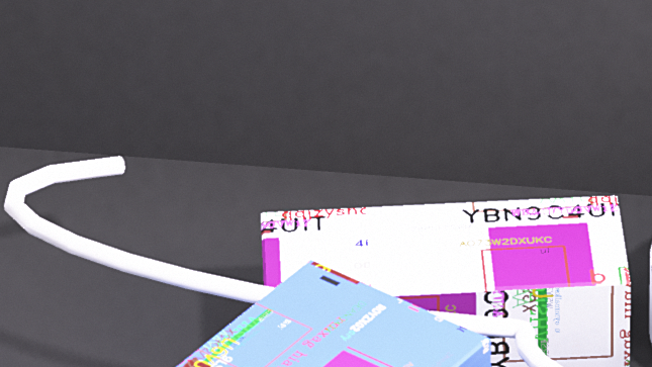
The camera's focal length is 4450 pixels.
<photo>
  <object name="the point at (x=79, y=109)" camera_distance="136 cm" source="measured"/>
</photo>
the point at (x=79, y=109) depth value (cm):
136
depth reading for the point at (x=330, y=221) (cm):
128
